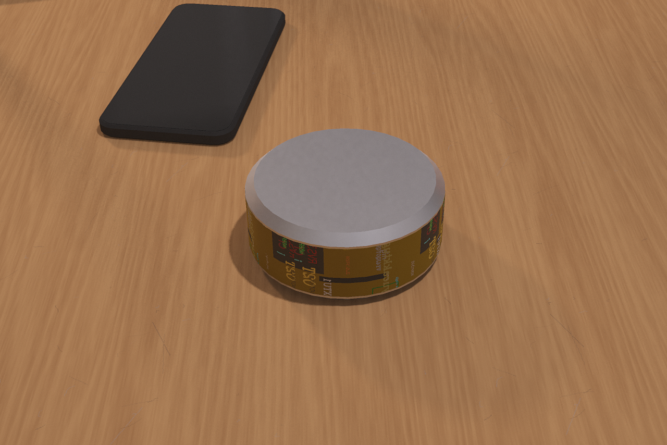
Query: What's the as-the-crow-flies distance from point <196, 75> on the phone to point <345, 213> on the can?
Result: Measured point to point, point <196, 75> on the phone and point <345, 213> on the can are 18.5 cm apart.
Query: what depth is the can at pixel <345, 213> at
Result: The distance between the lens and the can at pixel <345, 213> is 38.4 cm.
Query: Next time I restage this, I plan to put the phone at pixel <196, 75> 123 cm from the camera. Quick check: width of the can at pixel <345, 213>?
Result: The physical width of the can at pixel <345, 213> comes out to 8.1 cm.
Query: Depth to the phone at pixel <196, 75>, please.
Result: The phone at pixel <196, 75> has a depth from the camera of 53.1 cm.
